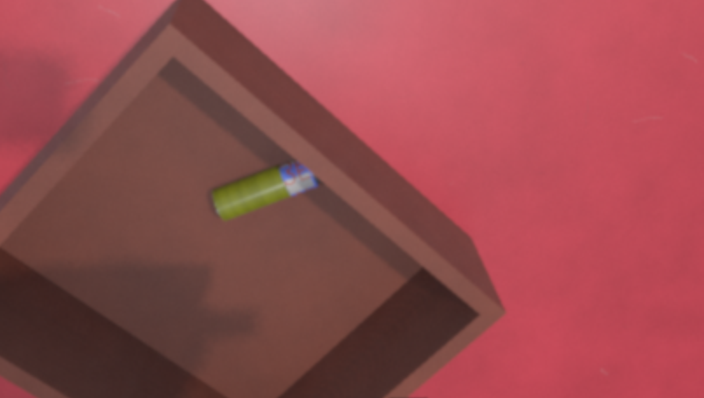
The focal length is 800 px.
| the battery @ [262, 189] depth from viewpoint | 32.4 cm |
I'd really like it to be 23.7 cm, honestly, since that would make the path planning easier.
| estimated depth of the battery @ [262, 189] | 32.4 cm |
